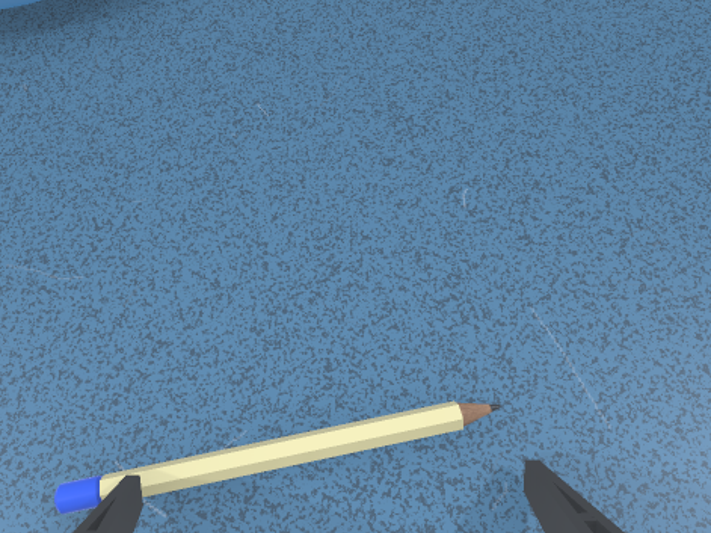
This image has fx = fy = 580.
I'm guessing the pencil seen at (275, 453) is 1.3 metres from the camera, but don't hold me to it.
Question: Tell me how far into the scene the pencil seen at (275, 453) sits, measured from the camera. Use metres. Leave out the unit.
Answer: 0.165

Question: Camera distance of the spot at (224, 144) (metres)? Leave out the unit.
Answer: 0.228

